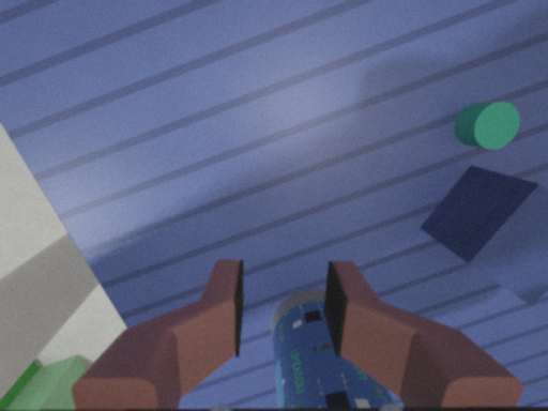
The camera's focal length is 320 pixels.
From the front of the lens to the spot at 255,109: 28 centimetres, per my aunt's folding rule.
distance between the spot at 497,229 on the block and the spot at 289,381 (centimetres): 20
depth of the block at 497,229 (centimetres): 24.6
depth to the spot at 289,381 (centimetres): 24.8
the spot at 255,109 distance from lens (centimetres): 28
